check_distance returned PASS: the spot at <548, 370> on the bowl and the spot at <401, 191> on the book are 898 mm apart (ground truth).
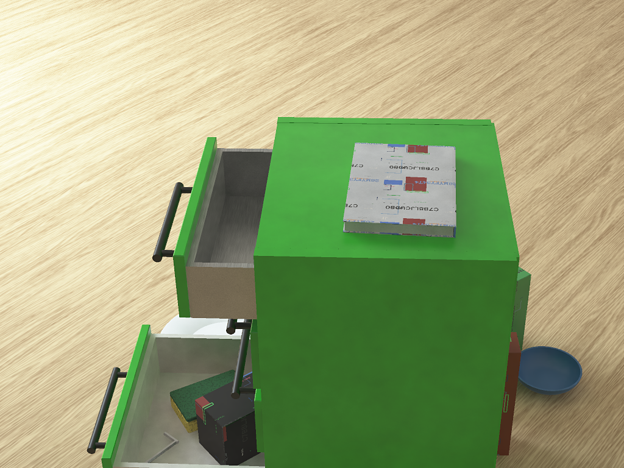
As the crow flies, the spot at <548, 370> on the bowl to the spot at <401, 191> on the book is 898 mm.
